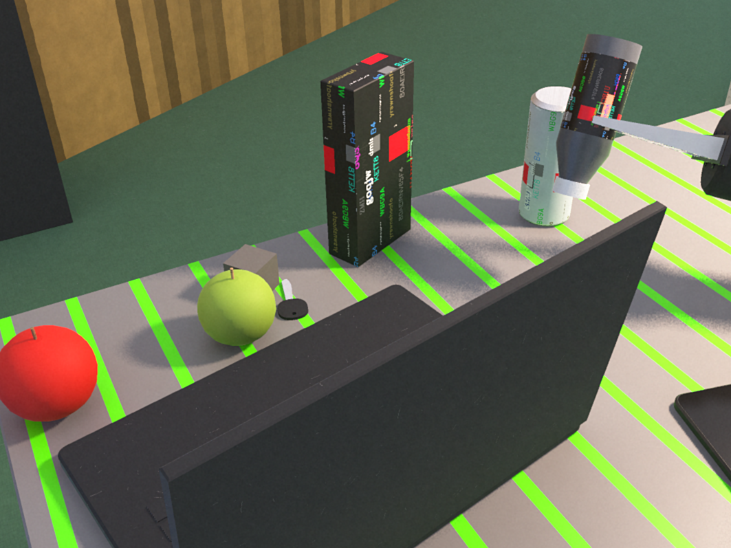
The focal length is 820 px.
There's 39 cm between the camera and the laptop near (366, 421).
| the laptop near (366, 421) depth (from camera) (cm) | 39 |
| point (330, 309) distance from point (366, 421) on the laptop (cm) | 34.4 |
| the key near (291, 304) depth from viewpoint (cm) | 73.1 |
